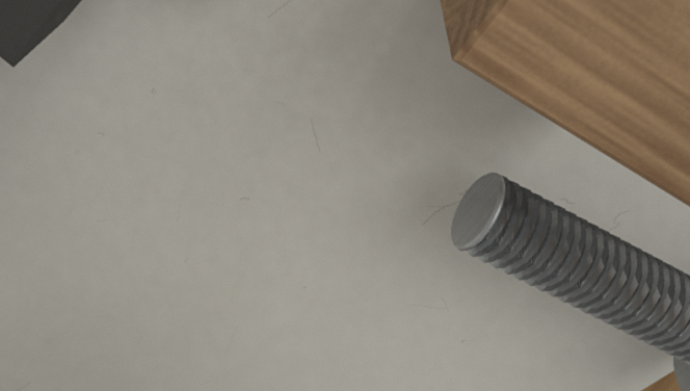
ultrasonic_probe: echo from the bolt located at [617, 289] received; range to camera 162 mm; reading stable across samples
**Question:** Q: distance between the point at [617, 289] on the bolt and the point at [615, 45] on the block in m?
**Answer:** 0.077 m.

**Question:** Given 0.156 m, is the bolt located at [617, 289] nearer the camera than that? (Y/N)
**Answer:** N.

